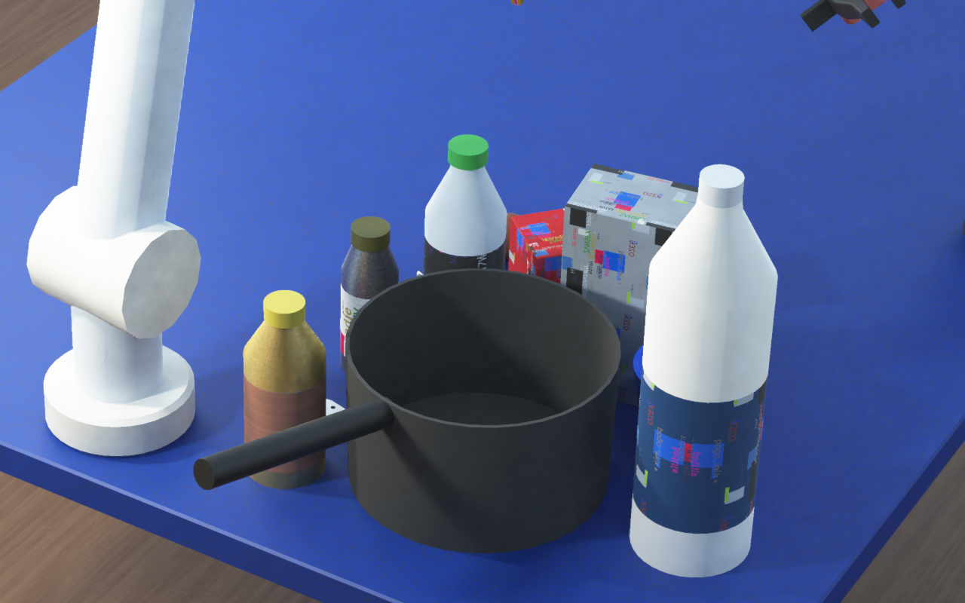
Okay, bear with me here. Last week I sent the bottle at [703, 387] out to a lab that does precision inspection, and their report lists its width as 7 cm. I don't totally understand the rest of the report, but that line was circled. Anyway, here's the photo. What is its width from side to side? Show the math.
Actual span = 7.0 cm (from the question)
Answer: 7.0 cm
